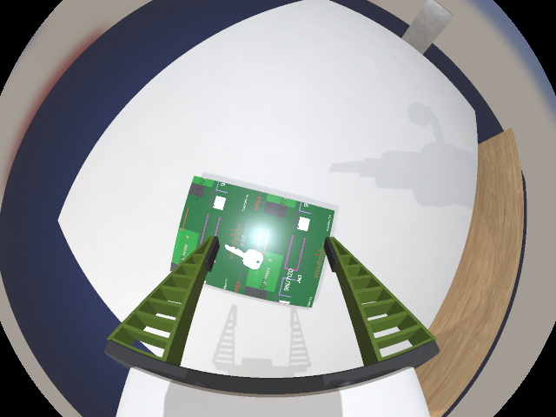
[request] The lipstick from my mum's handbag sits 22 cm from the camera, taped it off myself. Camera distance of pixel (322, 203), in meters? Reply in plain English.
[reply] Roughly 0.234 metres.
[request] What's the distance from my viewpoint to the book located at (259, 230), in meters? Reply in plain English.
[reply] Somewhere near 0.212 metres.
